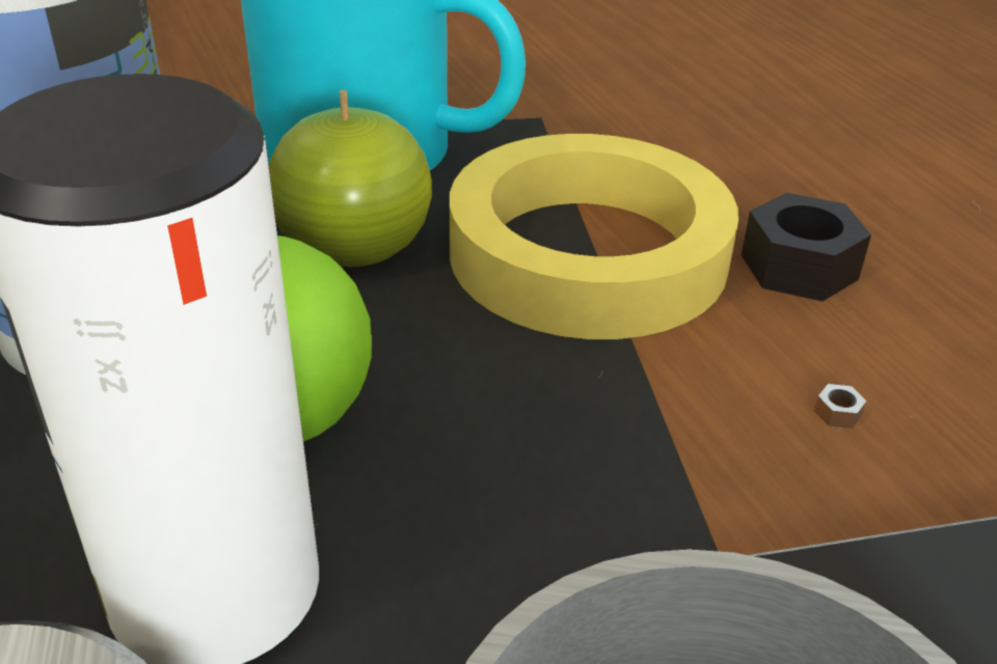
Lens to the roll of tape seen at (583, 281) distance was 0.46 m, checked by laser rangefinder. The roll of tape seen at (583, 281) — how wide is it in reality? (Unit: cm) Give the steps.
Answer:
Distance = 46.0 cm (given)
Edge pixels: (450, 236), (734, 236)
Span in pixels = 734 - 450 = 284 px
Focal length ≈ 1040 px
Physical span = distance * span in pixels / focal length = 46.0 * 284 / 1040 = 12.6 cm
